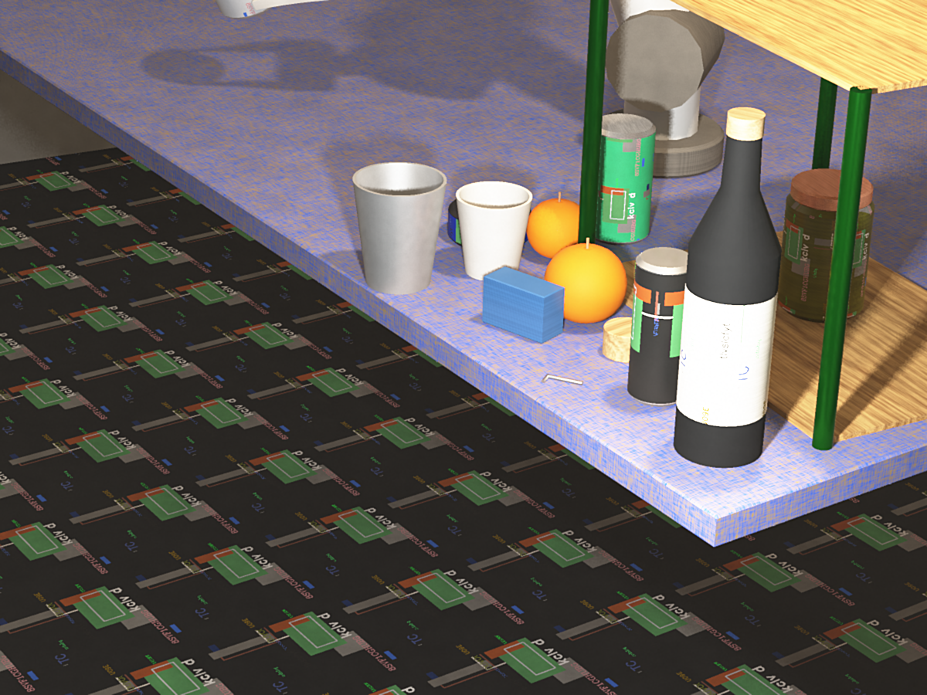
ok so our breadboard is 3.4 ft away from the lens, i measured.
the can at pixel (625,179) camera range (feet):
7.5
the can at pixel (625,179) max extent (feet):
0.4
